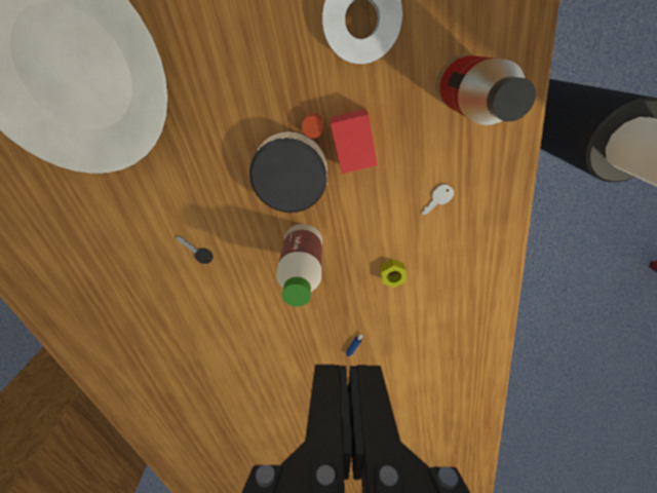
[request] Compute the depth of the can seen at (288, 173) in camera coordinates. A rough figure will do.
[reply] 37 centimeters
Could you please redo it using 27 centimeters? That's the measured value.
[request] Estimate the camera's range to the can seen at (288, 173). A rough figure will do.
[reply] 27 centimeters
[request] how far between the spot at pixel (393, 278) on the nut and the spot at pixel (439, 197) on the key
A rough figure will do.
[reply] 9 centimeters
